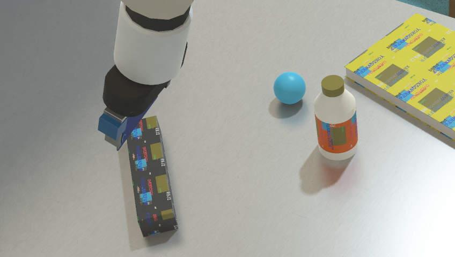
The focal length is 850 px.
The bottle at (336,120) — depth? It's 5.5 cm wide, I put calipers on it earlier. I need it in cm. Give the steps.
Real size = 5.5 cm, as given
Edges: (315, 119), (356, 116)
Size in pixels = sqrt((356 - 315)**2 + (119 - 116)**2) = 41 px
Distance = focal length * real size / size in pixels = 850 * 5.5 / 41 = 114.0 cm
